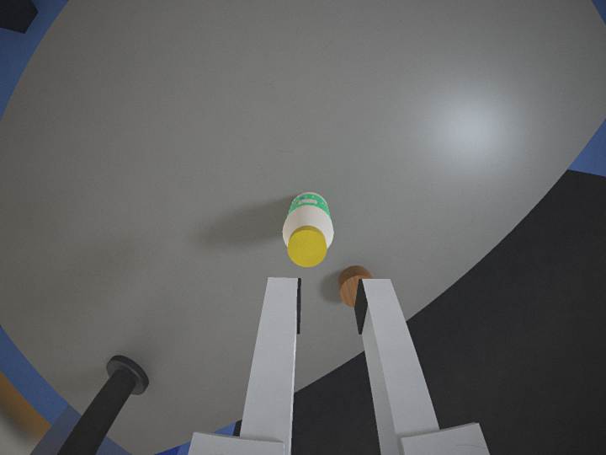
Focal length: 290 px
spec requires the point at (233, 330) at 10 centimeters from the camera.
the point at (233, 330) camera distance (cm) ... 40
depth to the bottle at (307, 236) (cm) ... 22
